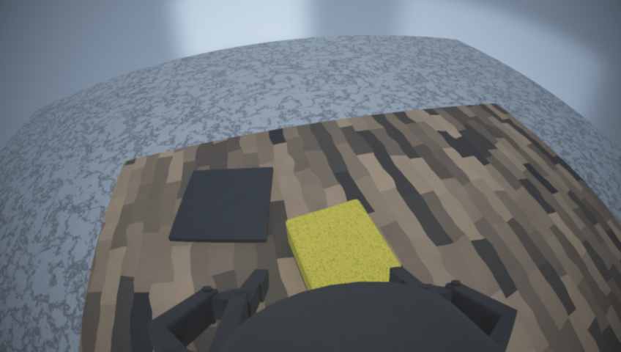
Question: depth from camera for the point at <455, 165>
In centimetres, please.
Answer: I'd estimate 33.5 centimeters.

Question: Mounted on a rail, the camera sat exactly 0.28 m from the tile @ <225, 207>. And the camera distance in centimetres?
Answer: The camera is 28 centimeters from the tile @ <225, 207>.

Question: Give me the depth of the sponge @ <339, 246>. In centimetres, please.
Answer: That's 20.5 centimeters.

